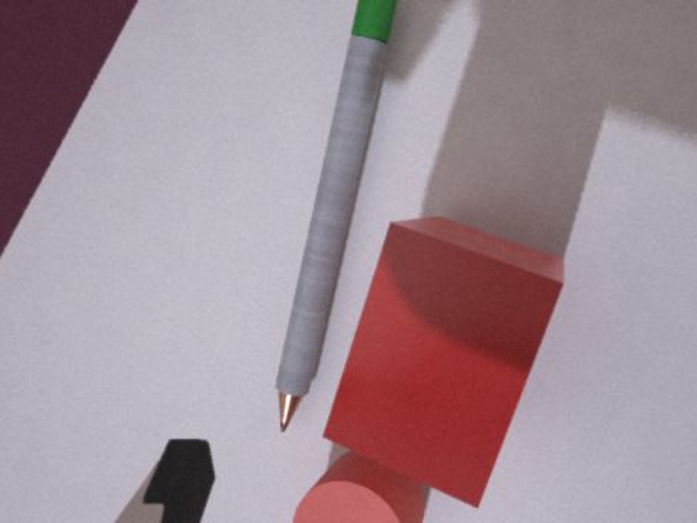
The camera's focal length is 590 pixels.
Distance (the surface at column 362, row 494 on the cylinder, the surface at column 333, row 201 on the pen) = 8 cm
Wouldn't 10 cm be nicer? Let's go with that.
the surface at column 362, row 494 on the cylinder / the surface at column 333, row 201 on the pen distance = 8 cm
